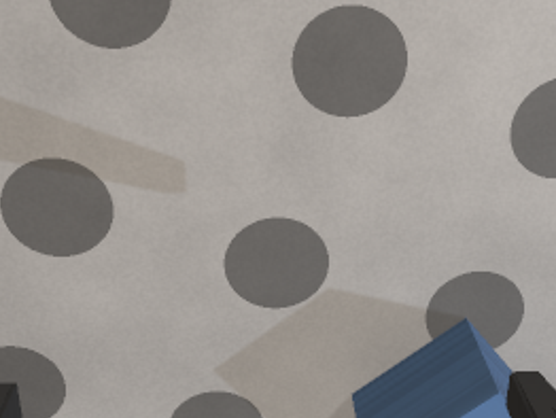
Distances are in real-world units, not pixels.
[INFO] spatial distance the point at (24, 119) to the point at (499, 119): 8.4 cm
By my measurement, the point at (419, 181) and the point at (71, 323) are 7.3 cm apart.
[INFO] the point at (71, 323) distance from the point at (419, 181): 7.3 cm
